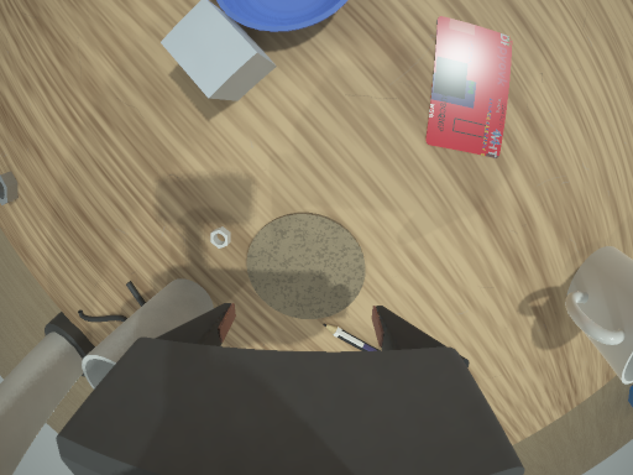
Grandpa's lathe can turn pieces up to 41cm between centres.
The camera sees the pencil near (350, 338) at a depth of 23cm.
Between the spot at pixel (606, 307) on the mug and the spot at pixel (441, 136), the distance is 19cm.
